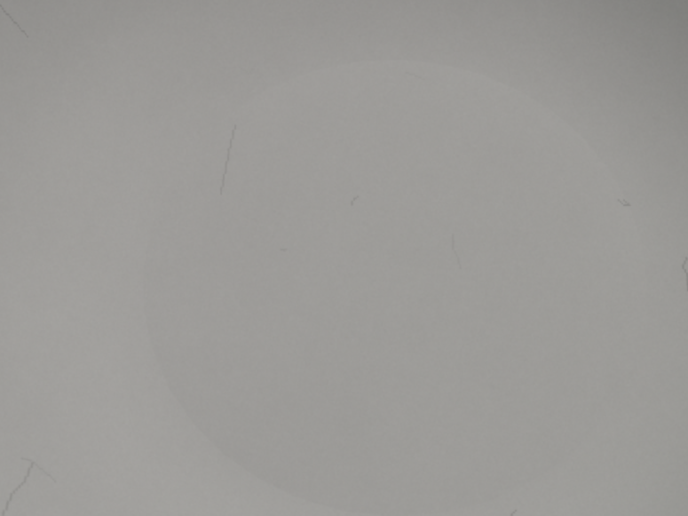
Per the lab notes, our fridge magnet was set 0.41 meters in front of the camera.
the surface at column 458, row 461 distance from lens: 0.32 meters
